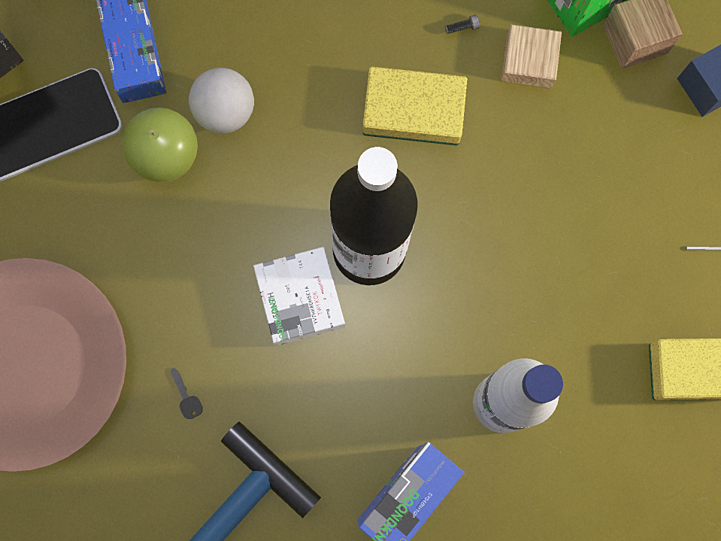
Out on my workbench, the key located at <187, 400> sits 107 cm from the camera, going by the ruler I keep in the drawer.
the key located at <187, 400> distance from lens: 107 cm
